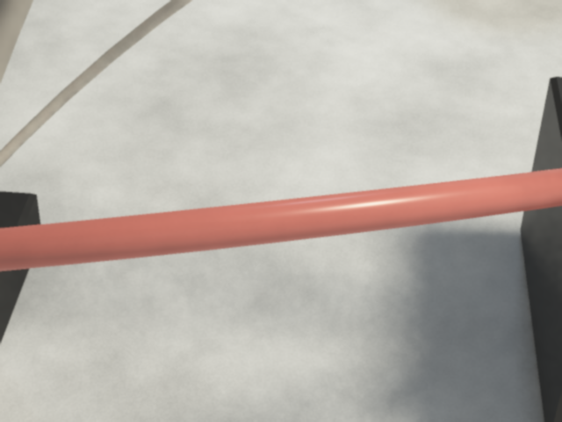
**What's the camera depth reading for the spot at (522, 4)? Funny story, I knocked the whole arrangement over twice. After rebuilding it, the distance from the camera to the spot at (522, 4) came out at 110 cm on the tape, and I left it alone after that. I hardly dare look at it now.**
110 cm

